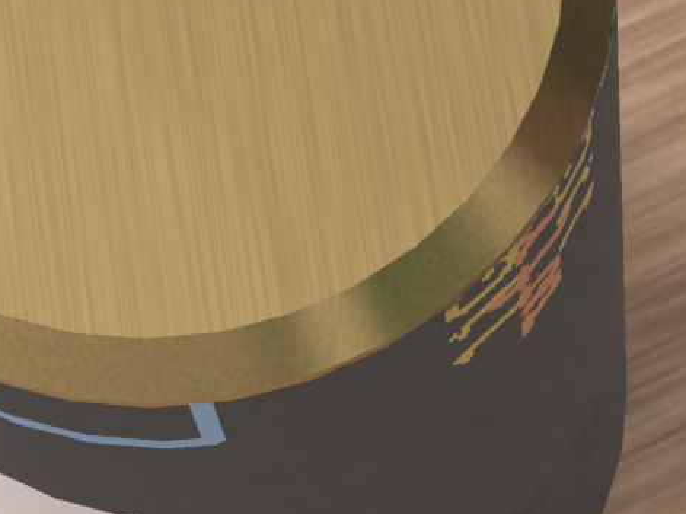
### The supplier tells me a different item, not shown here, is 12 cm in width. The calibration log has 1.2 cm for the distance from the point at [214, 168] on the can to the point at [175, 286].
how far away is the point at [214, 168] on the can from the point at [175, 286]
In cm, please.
1.2

